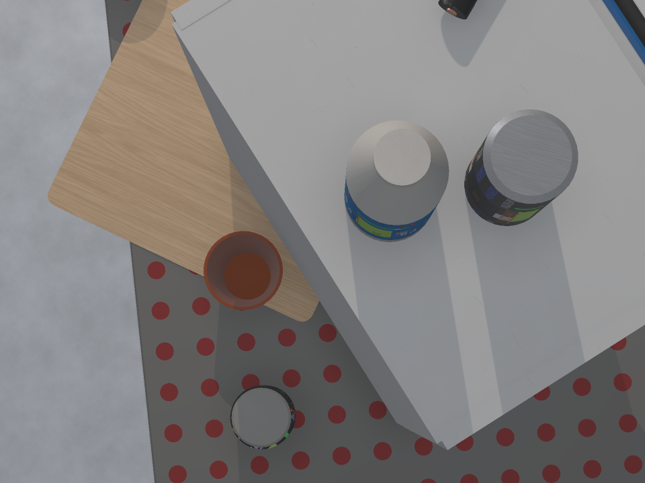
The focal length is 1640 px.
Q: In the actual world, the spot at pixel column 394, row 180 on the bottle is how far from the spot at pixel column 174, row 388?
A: 827 mm
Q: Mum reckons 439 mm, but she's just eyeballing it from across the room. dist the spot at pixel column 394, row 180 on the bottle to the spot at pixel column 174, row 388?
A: 827 mm
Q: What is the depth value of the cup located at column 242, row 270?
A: 1649 mm
